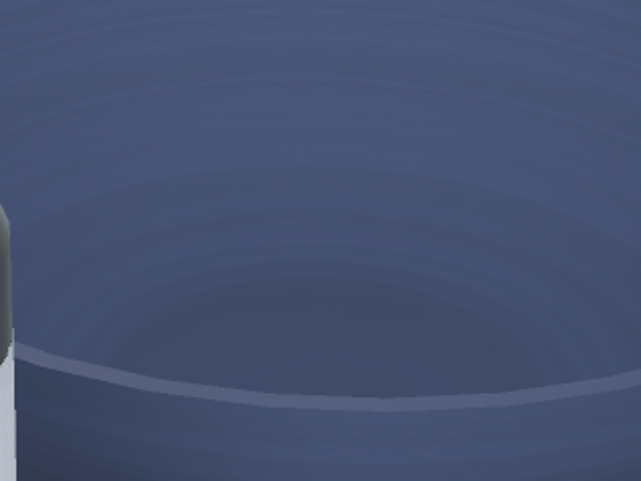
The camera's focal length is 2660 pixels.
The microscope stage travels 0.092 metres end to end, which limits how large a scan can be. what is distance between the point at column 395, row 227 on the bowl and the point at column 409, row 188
0.008 metres
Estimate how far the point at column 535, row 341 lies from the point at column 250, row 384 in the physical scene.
0.045 metres
